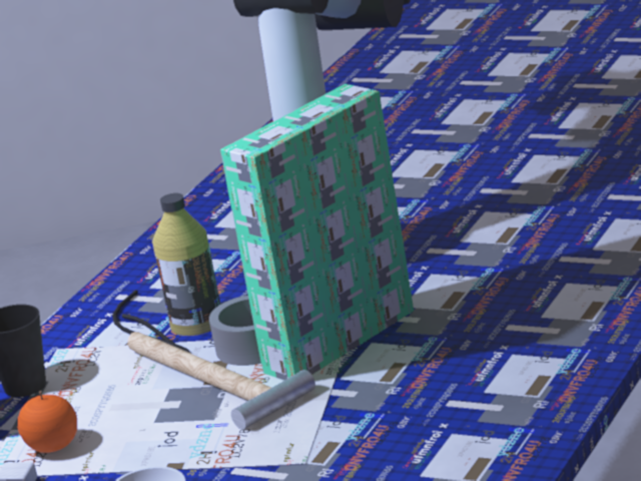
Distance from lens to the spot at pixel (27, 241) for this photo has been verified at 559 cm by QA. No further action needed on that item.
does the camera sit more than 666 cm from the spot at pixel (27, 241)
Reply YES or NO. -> NO
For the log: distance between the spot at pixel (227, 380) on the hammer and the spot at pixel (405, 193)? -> 57 cm
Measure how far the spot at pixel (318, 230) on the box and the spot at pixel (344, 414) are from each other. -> 22 cm
